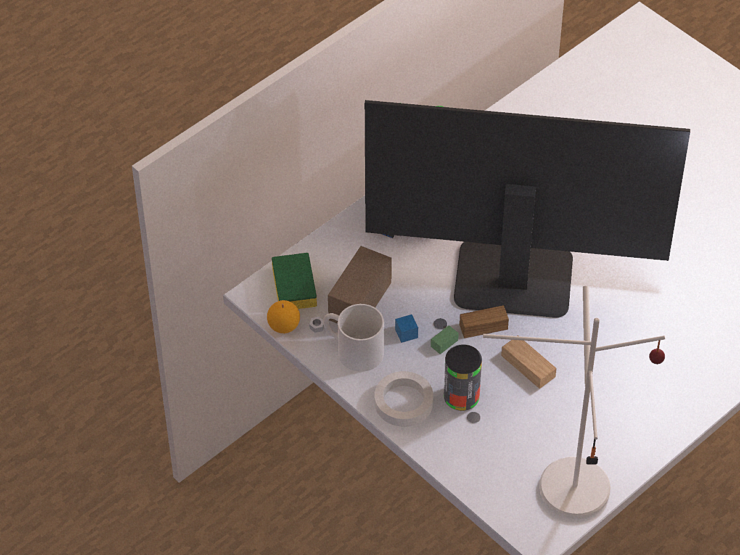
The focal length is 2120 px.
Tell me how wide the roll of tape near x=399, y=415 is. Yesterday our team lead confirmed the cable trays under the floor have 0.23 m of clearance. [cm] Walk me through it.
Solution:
Distance from the camera ~ 388.1 cm
Endpoints: (374, 398), (433, 398)
Apparent size = 433 - 374 = 59 px
Actual size = distance from the camera * apparent size / focal length = 388.1 * 59 / 2120 = 10.8 cm
